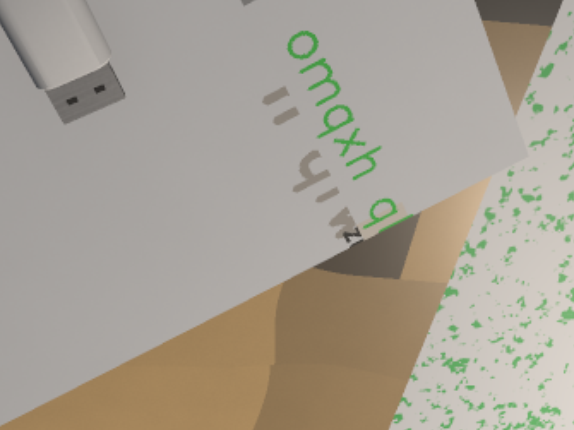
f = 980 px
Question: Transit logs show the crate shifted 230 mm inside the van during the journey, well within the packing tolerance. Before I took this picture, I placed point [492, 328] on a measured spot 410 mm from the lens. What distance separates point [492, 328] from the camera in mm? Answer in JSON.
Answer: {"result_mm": 410}

